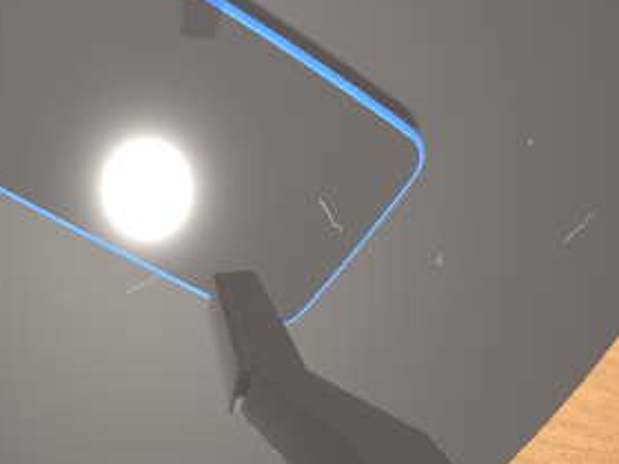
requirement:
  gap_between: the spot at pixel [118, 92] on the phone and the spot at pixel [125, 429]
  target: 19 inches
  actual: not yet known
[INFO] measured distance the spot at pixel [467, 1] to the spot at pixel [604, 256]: 4.6 inches
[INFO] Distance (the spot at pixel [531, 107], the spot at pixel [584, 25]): 1.2 inches
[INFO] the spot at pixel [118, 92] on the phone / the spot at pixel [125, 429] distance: 4.9 inches
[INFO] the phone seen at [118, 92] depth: 5.3 inches
